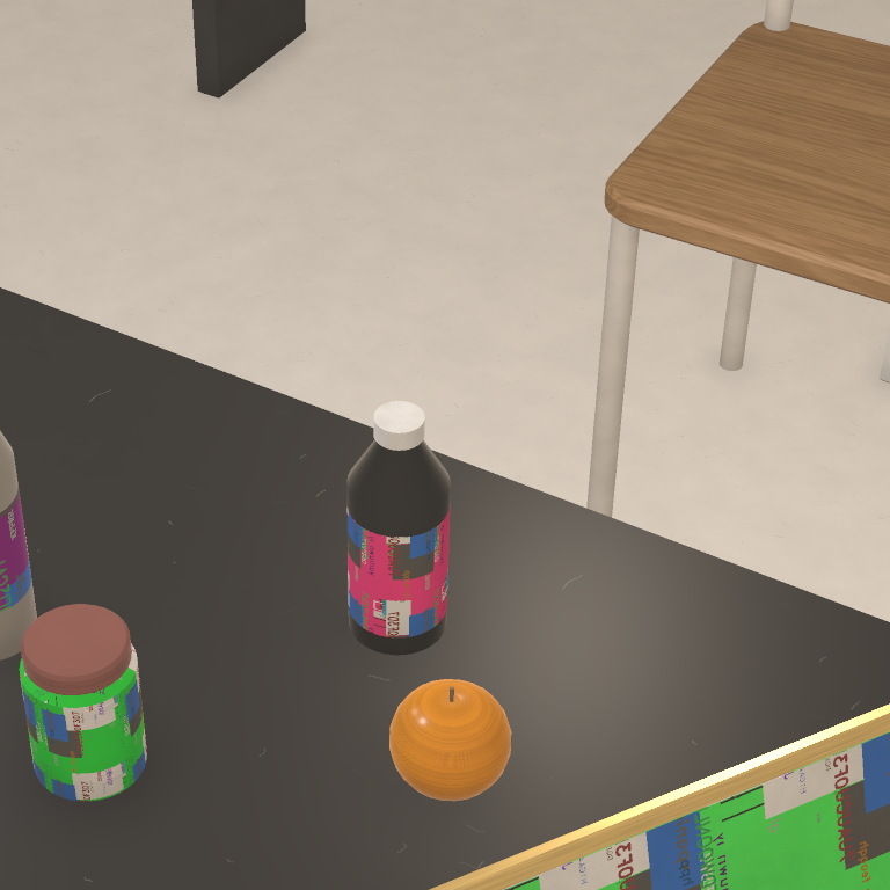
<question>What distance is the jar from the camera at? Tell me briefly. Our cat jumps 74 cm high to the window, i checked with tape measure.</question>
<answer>Estimated at 115 cm.</answer>
